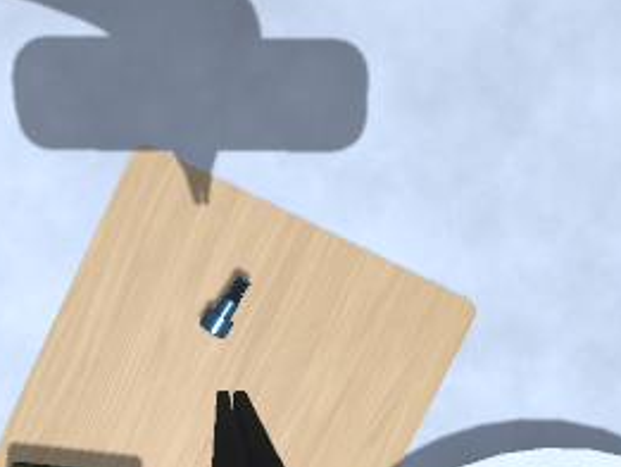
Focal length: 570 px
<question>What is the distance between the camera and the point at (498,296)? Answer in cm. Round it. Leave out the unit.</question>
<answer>33</answer>
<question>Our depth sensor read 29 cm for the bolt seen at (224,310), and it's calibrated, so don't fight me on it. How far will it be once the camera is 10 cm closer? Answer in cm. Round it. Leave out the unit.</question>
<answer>19</answer>
